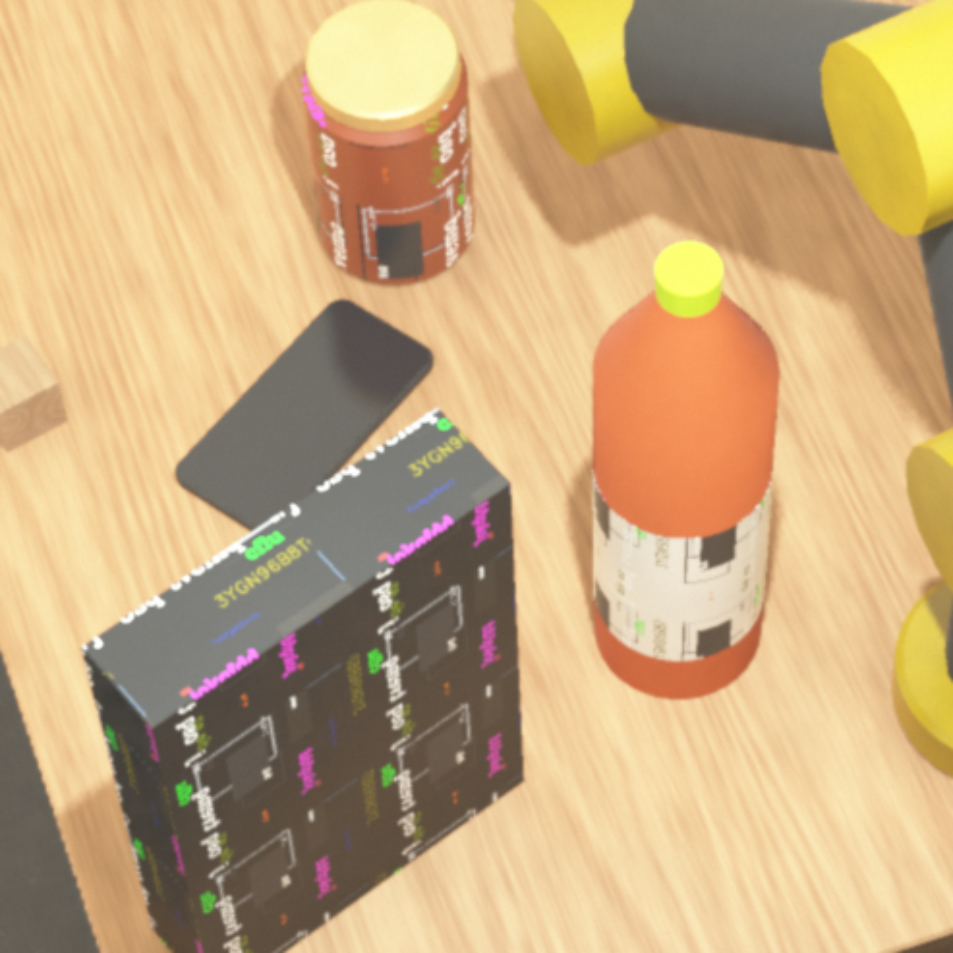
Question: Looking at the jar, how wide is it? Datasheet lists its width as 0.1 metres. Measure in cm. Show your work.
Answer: True size = 10.0 cm (your figure)
Answer: 10.0 cm
